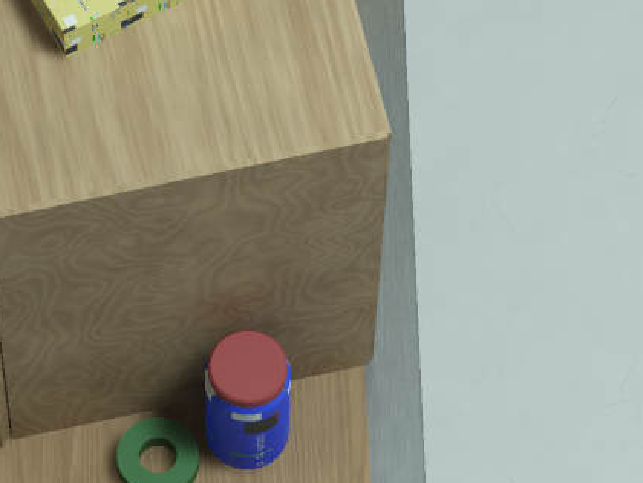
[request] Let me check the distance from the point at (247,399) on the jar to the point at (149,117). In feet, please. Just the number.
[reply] 1
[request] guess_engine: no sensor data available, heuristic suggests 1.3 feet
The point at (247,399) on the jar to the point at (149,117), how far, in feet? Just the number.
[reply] 1
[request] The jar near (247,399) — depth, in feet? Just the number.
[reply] 11
